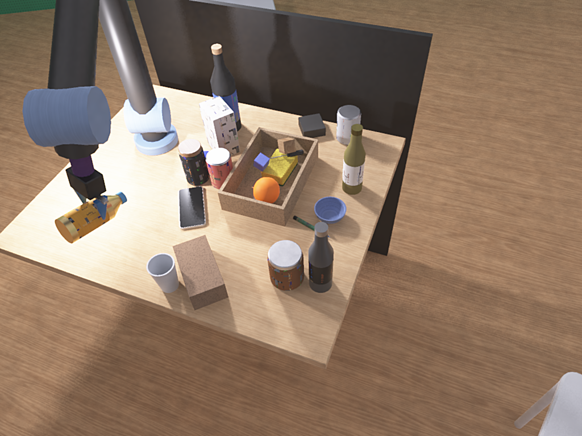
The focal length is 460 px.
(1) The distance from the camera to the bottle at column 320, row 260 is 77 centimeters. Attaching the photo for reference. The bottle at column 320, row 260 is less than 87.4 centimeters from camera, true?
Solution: Yes.
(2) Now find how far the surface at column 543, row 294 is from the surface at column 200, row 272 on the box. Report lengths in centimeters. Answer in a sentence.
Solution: As the crow flies, the surface at column 200, row 272 on the box to the surface at column 543, row 294 is 115.3 centimeters.
